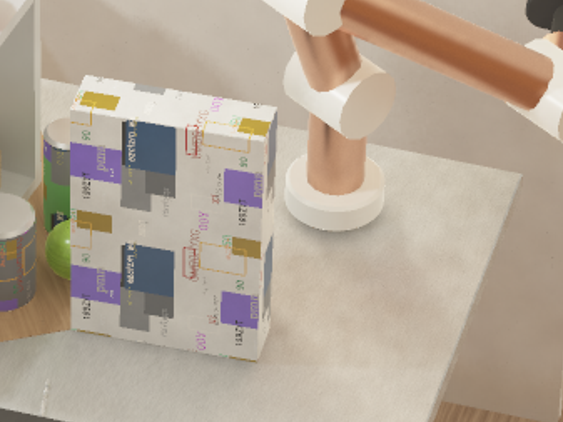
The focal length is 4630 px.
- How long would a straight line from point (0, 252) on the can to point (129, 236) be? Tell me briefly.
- Straight-line distance, point (0, 252) on the can to point (129, 236): 0.15 m.
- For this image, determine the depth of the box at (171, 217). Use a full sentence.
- The distance between the lens and the box at (171, 217) is 4.76 m.
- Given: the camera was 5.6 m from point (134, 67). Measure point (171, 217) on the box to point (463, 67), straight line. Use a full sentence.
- A string stretched from point (171, 217) on the box to point (463, 67) would measure 0.37 m.
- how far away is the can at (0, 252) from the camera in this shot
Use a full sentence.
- Relative to the camera, the can at (0, 252) sits at a depth of 4.86 m.
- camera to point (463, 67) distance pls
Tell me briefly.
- The range from the camera to point (463, 67) is 4.89 m.
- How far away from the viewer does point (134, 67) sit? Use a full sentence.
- Seen from the camera, point (134, 67) lies at a depth of 5.6 m.
